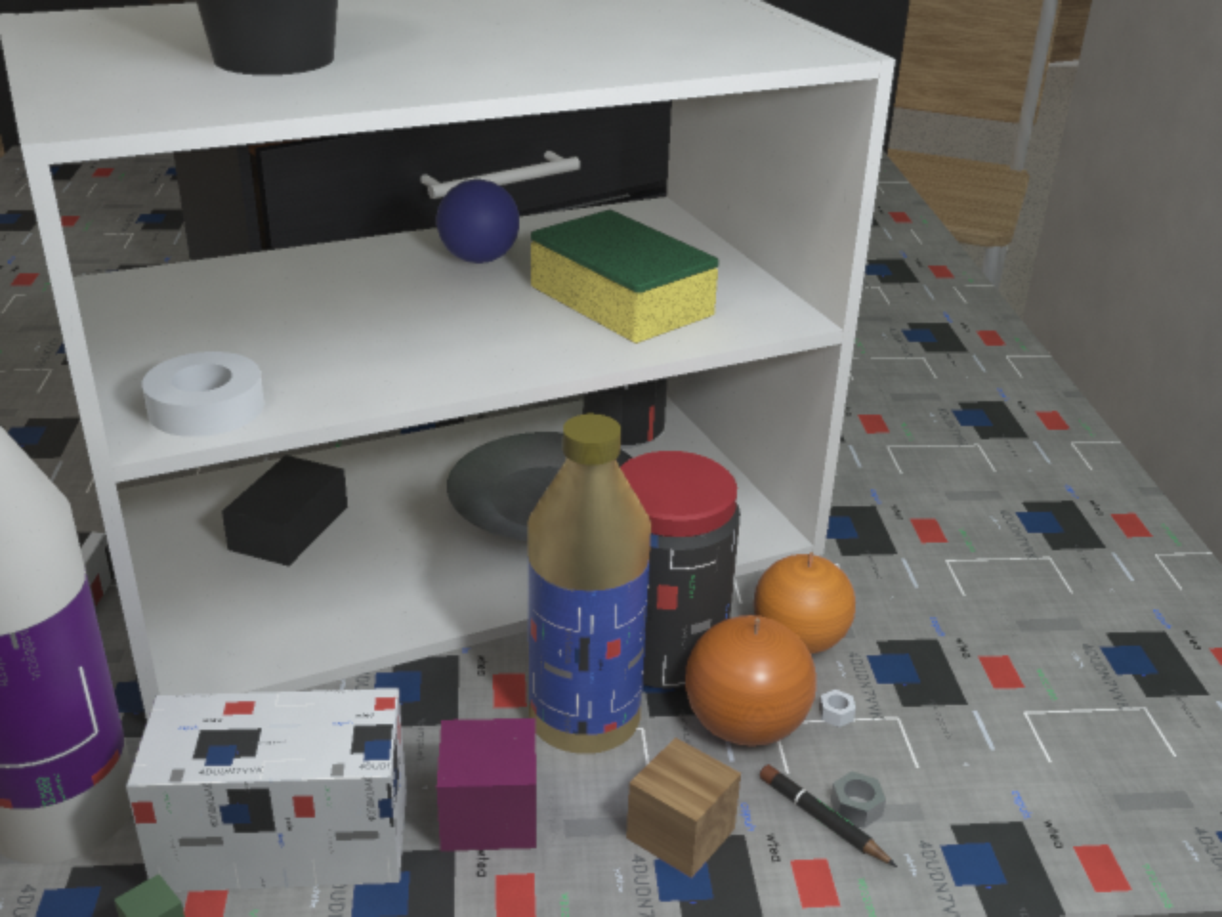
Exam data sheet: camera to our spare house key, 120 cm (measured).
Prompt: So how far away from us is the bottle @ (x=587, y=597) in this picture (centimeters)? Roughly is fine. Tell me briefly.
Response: I'd estimate 68 cm.

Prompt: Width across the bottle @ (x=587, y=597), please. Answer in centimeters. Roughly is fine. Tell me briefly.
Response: I'd say 6 cm.

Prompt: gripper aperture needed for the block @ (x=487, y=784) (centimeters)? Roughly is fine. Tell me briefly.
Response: Maybe 5 cm.

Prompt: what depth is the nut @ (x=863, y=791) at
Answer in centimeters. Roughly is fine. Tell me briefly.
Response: 71 cm, roughly.

